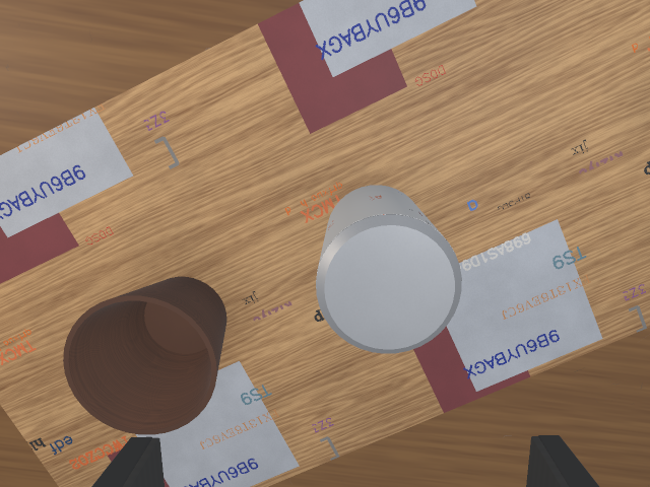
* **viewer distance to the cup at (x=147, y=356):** 34 centimetres.
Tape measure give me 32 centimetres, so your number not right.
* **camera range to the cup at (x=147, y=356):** 32 centimetres.
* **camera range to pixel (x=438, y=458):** 35 centimetres.
